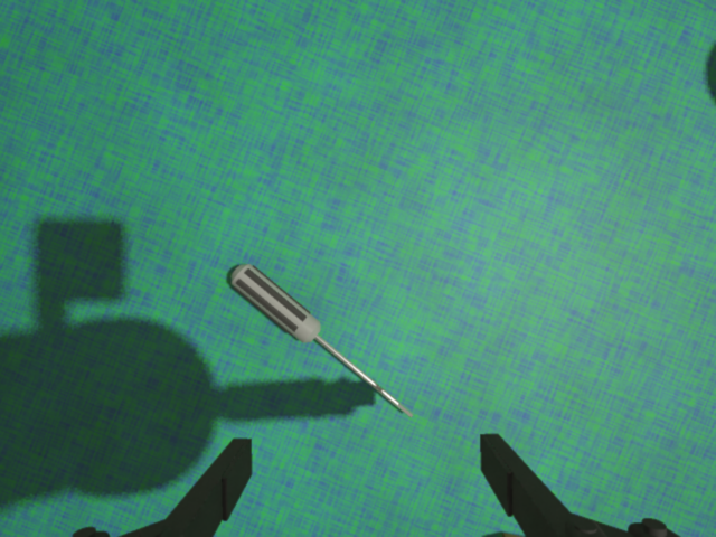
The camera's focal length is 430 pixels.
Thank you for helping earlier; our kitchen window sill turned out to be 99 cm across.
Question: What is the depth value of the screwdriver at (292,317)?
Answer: Approximately 22.5 cm.

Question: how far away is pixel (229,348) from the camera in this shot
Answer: 24 cm or so.

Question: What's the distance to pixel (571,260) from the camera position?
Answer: Approximately 23.9 cm.

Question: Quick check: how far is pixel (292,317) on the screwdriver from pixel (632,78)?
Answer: Straight line: 22.7 cm.

